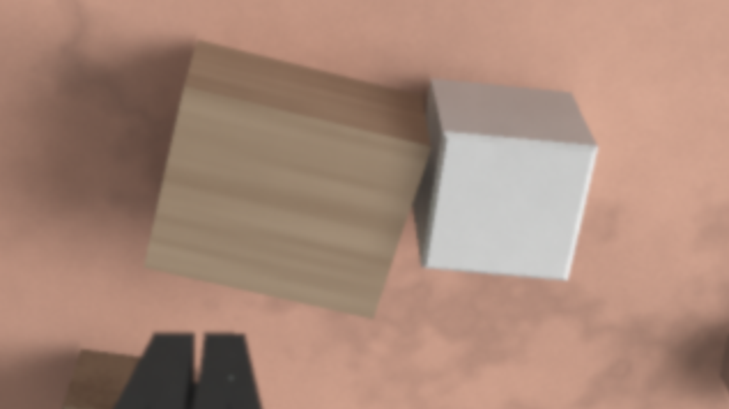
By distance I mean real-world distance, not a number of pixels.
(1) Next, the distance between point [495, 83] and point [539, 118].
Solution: 0.7 inches
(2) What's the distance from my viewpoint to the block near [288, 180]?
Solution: 8.8 inches
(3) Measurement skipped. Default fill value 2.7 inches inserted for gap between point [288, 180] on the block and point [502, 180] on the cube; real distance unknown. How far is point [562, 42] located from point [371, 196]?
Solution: 2 inches
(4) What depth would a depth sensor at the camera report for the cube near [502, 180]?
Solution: 8.7 inches
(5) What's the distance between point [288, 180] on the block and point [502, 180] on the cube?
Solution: 1.5 inches
